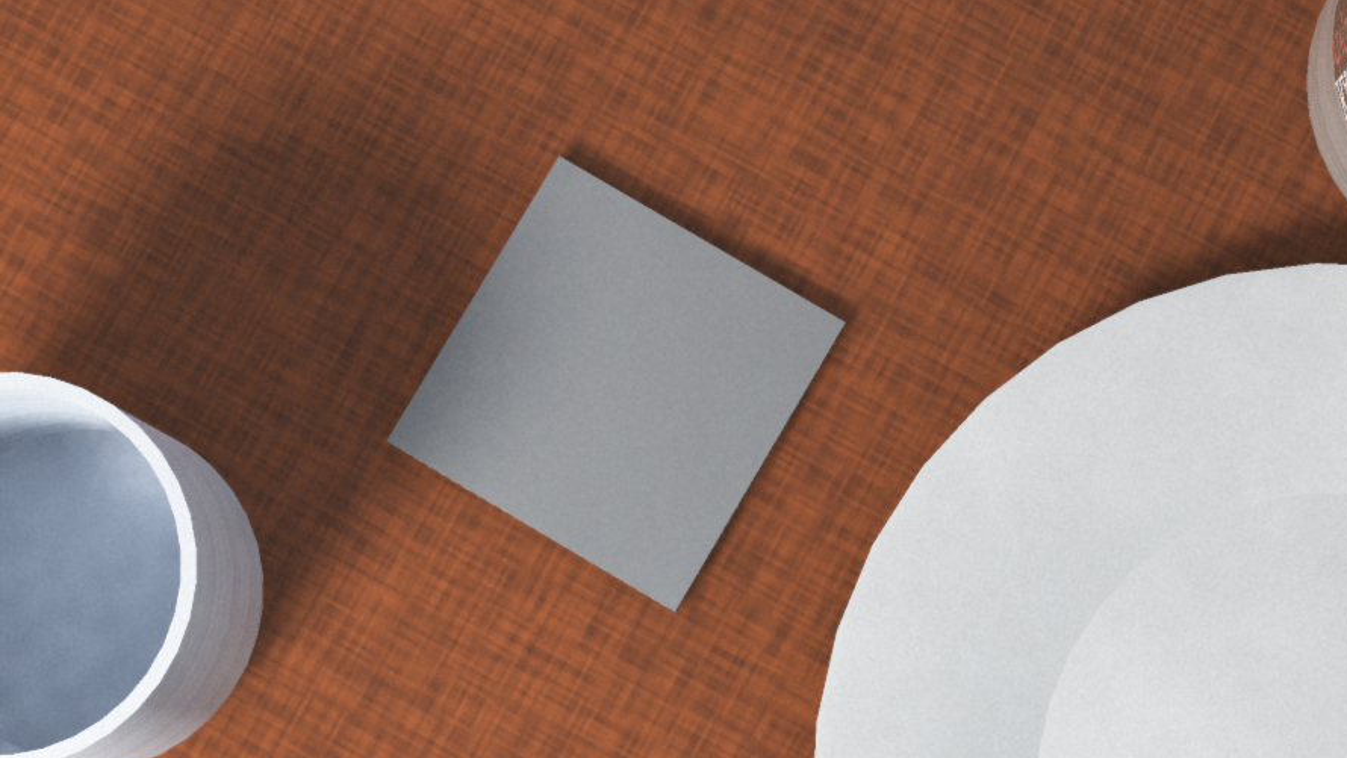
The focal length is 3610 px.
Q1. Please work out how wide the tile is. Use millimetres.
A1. 75 millimeters

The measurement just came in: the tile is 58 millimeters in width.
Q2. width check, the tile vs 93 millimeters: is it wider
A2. no

